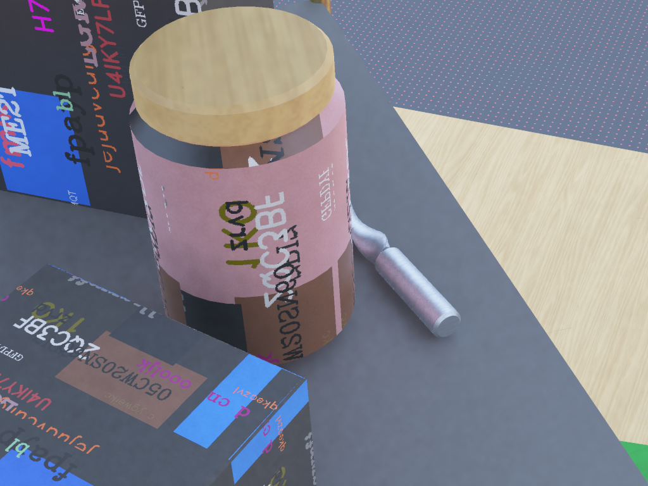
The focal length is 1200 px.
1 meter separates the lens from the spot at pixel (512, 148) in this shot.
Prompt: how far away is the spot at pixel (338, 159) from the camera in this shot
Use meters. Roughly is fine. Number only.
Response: 0.38

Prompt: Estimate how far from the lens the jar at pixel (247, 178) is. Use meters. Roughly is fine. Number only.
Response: 0.36

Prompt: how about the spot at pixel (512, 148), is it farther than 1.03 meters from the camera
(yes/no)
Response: no

